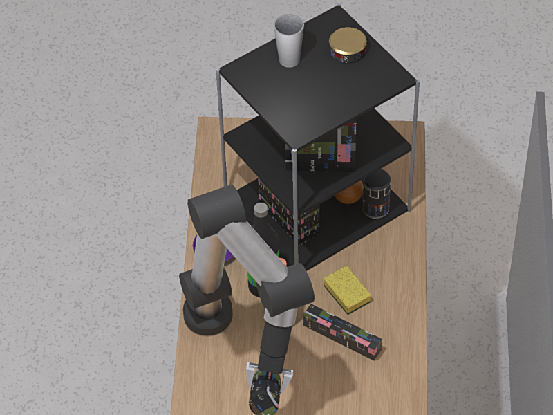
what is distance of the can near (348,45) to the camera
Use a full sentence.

In camera coordinates, the can near (348,45) has a depth of 3.98 meters.

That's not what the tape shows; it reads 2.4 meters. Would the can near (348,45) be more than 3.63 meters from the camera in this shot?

no

